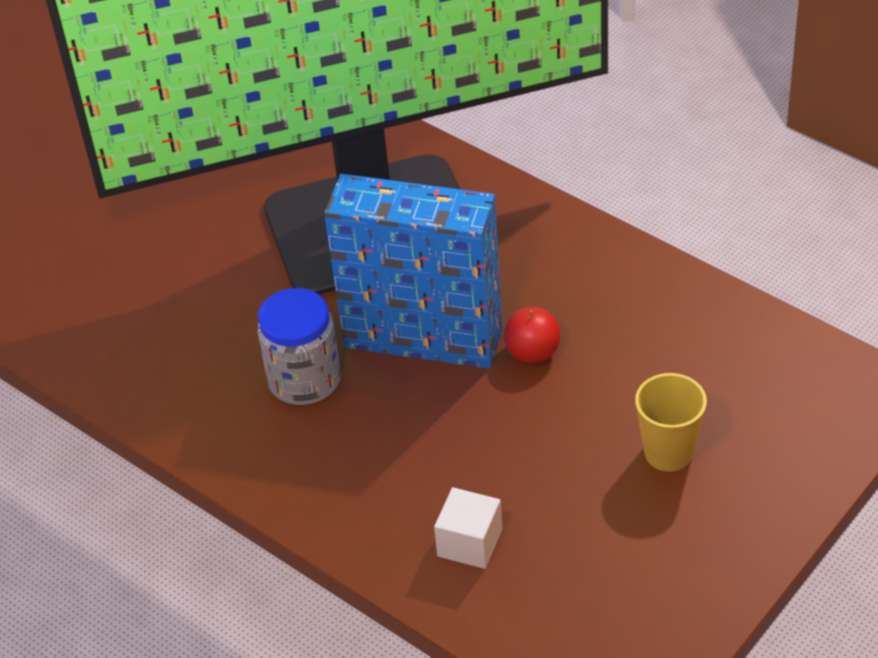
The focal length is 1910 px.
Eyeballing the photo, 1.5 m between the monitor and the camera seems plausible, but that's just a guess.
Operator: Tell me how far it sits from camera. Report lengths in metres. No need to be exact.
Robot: 2 m
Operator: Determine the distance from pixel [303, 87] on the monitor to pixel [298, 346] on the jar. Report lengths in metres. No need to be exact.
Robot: 0.3 m
